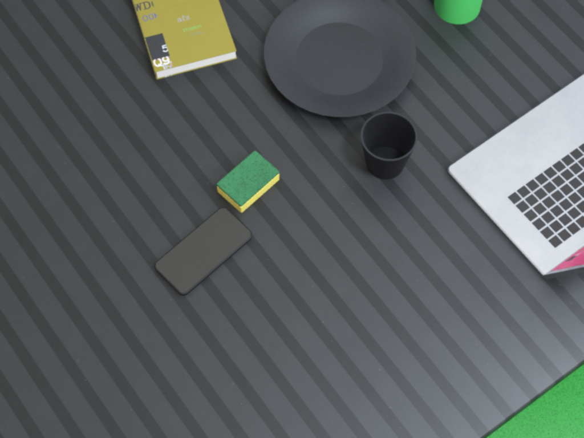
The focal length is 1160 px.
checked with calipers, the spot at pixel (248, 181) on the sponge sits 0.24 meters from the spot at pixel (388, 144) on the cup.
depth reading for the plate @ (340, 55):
1.98 meters
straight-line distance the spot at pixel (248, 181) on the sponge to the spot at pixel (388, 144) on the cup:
0.24 meters
